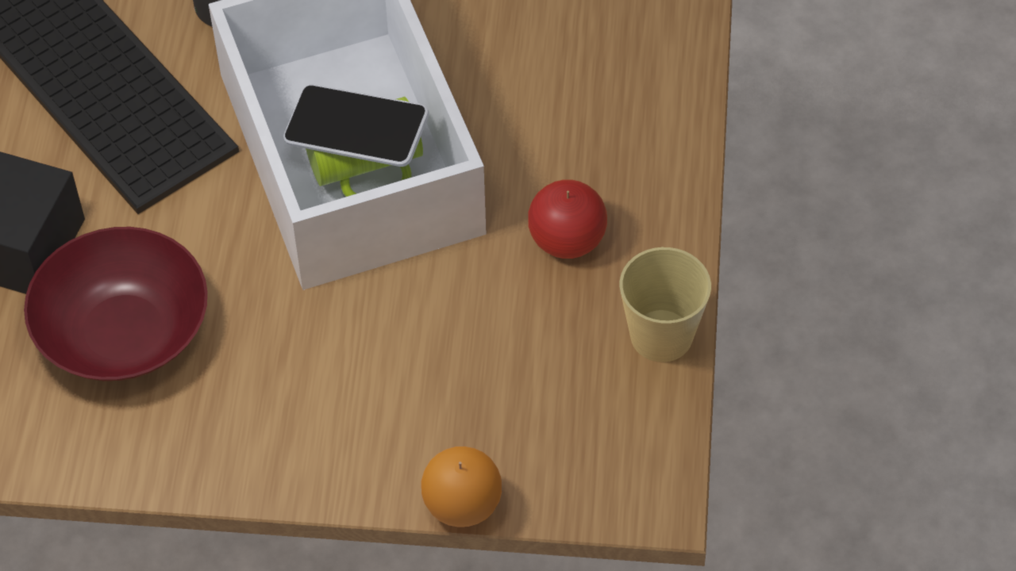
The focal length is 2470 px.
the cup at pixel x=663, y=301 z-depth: 8.2 feet.
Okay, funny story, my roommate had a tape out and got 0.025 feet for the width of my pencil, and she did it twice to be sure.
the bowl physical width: 0.6 feet.
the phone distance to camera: 8.3 feet.
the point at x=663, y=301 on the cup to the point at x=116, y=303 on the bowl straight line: 1.8 feet.
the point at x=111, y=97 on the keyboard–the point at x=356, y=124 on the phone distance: 1 foot.
